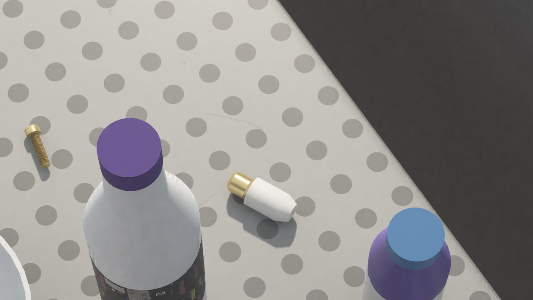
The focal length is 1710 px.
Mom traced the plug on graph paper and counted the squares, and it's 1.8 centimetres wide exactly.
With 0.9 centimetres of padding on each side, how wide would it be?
3.6 centimetres

